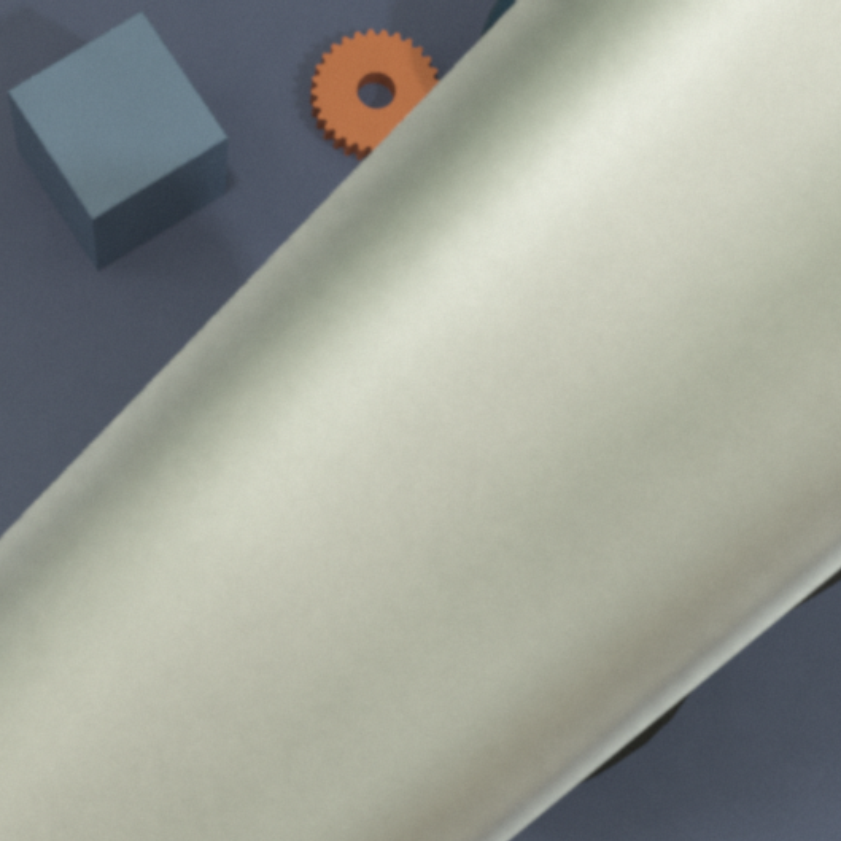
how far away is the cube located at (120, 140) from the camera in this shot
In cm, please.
61.5cm

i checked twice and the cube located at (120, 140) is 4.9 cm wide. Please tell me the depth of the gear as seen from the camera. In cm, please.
66cm

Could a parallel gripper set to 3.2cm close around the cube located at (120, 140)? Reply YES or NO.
NO

